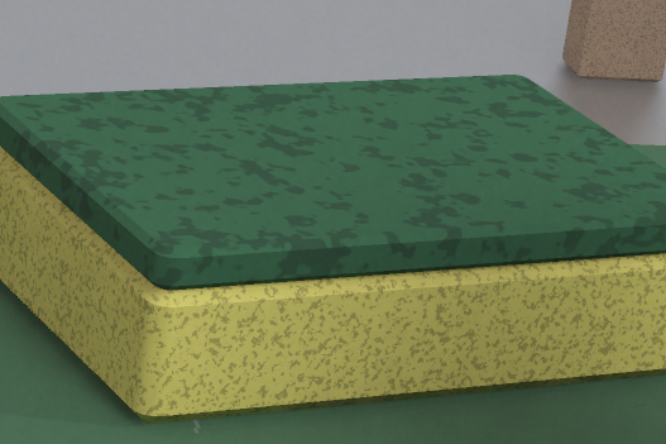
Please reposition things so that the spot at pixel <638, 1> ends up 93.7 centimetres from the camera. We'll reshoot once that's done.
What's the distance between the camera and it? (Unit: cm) About 320.4 cm.
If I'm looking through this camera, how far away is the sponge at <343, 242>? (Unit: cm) About 46 cm.
